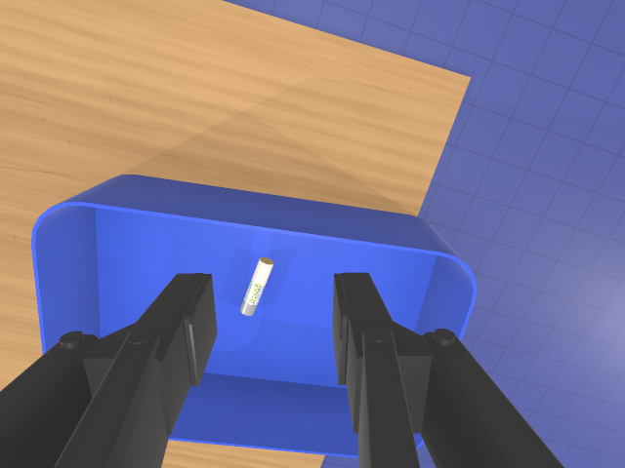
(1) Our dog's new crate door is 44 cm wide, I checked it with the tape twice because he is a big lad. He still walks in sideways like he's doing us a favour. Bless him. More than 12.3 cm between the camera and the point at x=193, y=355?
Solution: No
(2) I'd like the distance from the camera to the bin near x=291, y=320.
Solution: 29.3 cm
